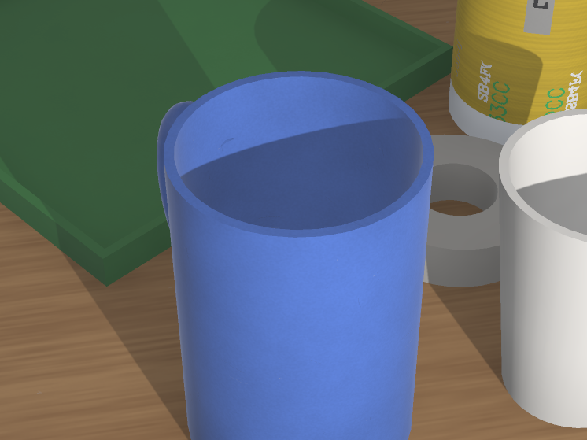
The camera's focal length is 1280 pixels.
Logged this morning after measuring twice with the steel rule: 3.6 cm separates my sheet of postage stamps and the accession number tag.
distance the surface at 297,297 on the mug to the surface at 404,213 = 3.7 cm
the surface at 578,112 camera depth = 41.1 cm
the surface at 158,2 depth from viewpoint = 63 cm
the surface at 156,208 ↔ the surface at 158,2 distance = 15.7 cm
